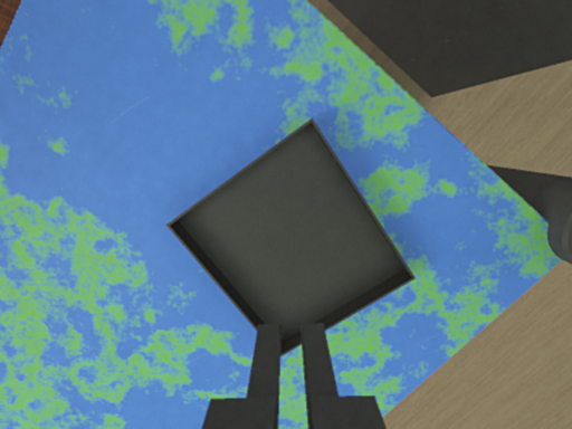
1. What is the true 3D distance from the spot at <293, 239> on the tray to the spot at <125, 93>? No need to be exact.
The distance is about 21 cm.
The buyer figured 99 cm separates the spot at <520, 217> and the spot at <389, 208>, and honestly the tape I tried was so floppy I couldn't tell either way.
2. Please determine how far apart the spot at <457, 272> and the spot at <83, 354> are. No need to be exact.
Looks like 45 cm.
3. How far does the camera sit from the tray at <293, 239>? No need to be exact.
The camera is 30 cm from the tray at <293, 239>.
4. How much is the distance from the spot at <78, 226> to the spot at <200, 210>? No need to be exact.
That's roughly 13 cm.
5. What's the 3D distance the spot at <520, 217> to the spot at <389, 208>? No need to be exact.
Close to 14 cm.
